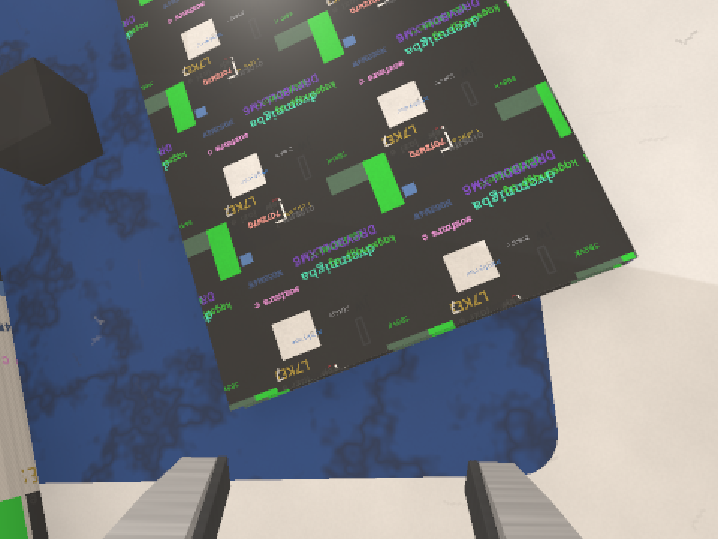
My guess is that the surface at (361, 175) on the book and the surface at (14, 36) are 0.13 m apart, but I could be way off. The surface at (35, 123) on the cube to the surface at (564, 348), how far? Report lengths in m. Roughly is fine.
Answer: 0.18 m
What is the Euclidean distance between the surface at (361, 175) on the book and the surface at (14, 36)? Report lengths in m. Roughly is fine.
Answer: 0.17 m
